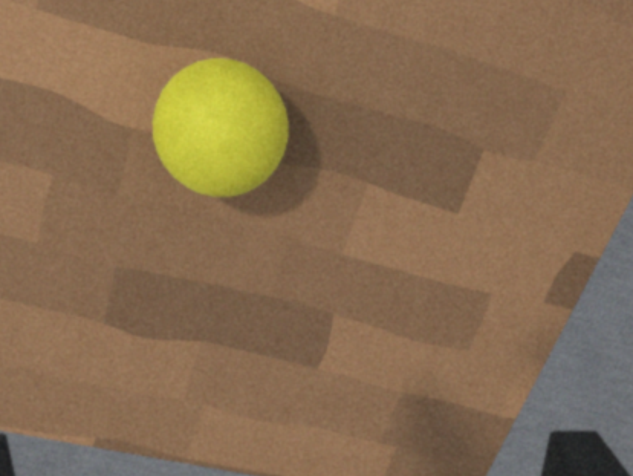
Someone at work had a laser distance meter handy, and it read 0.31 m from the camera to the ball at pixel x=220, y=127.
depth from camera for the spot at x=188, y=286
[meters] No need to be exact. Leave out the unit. 0.41
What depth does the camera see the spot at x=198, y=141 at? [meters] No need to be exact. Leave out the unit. 0.31
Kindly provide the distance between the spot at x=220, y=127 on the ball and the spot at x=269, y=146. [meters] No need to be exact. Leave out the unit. 0.03
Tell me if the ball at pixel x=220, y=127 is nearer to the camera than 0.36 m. yes
